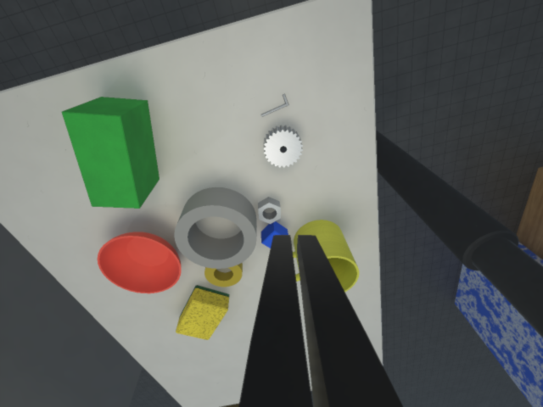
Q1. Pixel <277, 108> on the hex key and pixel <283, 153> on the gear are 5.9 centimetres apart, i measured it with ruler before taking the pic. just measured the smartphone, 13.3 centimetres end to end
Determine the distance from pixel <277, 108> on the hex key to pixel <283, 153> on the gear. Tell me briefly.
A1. You said it's 5.9 centimetres.

